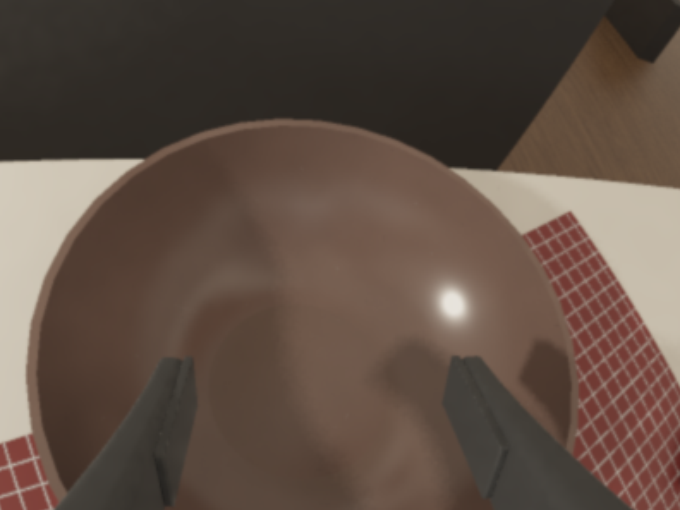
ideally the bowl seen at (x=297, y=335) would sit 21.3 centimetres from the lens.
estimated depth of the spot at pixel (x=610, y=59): 220.2 centimetres.
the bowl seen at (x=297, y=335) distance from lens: 17.7 centimetres.
